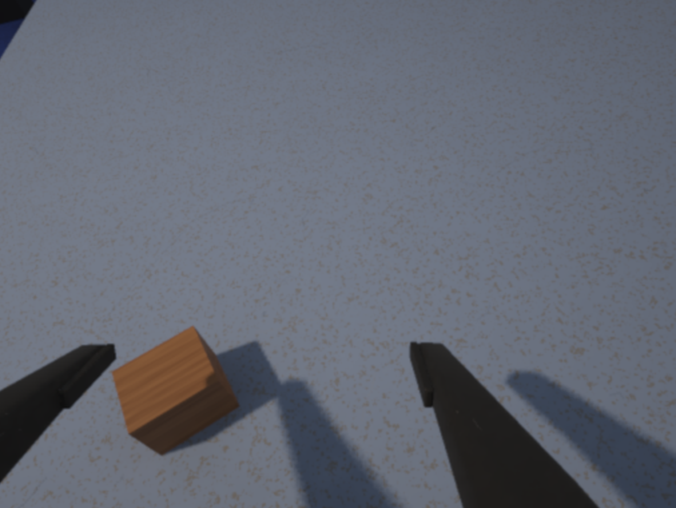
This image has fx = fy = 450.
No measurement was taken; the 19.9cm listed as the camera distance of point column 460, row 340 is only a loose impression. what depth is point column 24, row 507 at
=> Roughly 13.8cm.
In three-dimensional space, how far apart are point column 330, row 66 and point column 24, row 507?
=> Roughly 25.8cm.
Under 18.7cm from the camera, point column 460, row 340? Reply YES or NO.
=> YES.
